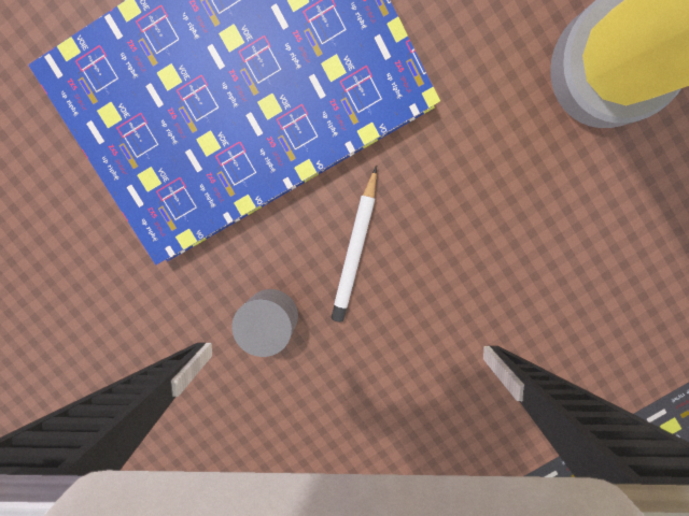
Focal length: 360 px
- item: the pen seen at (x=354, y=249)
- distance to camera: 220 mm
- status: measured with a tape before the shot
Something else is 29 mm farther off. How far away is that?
It works out to 249 mm.
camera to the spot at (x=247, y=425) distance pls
The camera is 248 mm from the spot at (x=247, y=425).
